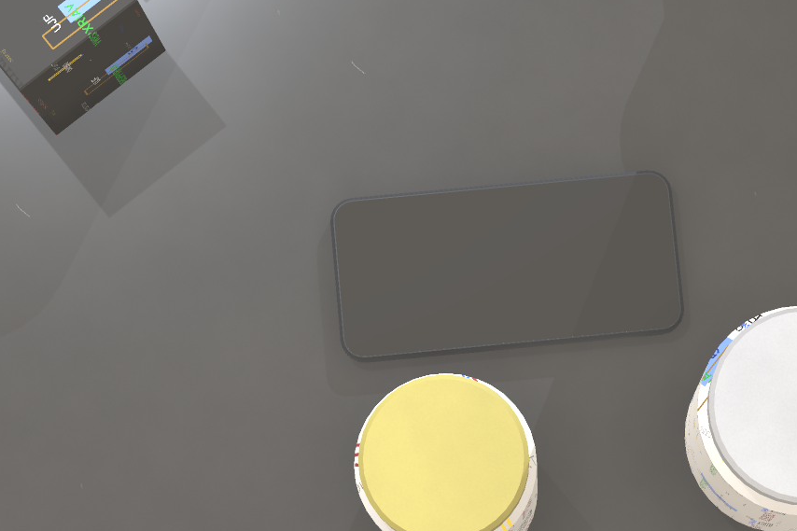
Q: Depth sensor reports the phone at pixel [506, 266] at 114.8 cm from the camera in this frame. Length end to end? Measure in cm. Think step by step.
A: Distance ≈ 114.8 cm (from the question)
Opposite edges: (335, 282), (677, 250)
Span in the image = √((677 − 335)² + (282 − 250)²) = 343 px
Focal length ≈ 2560 px
True span = distance × span in the image ÷ focal length = 114.8 × 343 ÷ 2560 = 15.4 cm
